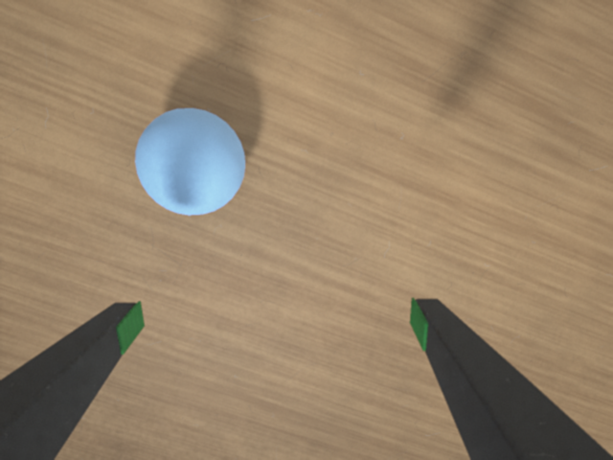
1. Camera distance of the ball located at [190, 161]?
130 mm
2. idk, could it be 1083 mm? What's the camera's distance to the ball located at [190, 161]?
130 mm
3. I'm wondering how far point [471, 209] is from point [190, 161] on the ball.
123 mm
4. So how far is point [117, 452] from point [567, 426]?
232 mm
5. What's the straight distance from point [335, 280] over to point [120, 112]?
119 mm
